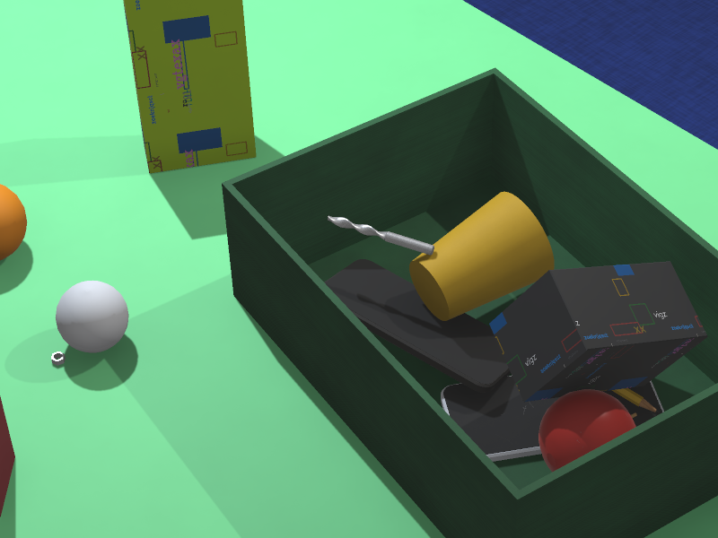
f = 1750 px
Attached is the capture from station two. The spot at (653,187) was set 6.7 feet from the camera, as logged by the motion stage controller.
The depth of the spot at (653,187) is 6.7 feet.
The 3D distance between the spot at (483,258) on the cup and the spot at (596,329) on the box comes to 0.7 feet.
